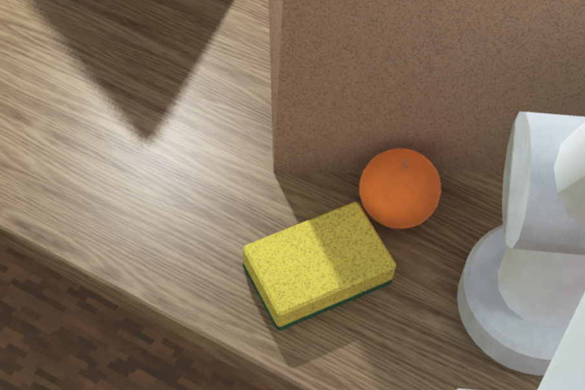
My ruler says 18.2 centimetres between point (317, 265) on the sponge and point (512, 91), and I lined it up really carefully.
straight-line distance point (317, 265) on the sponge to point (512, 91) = 18.2 centimetres
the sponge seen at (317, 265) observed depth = 79.4 centimetres
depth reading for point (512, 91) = 79 centimetres
